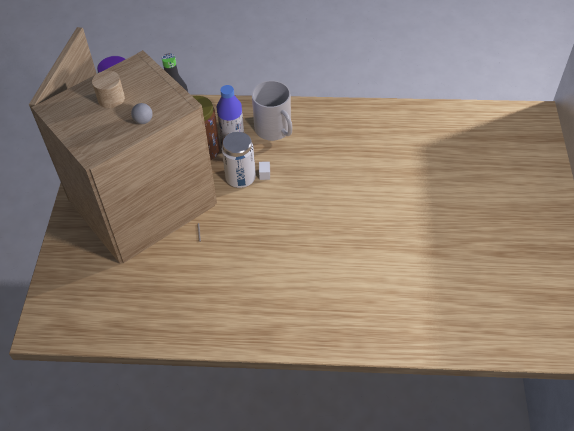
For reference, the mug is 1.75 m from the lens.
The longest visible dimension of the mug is 0.14 m.
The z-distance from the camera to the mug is 1.75 m.
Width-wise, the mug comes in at 0.09 m.
